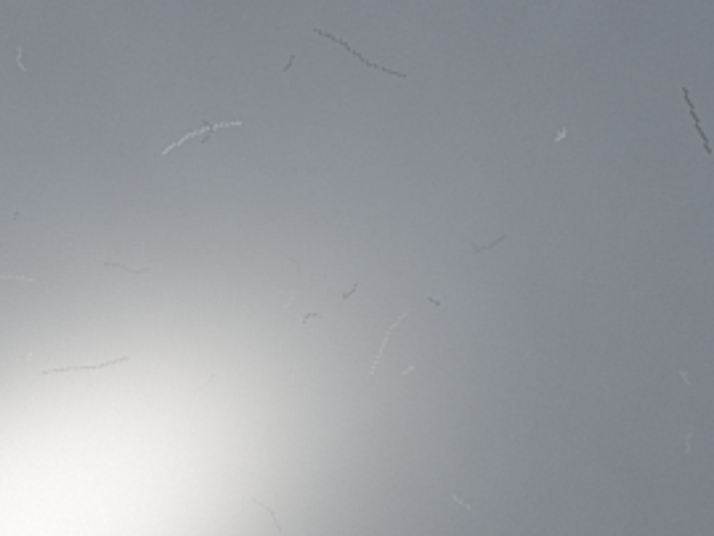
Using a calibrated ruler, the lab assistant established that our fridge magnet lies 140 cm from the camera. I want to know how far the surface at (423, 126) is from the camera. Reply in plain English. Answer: It's about 28.1 cm away.
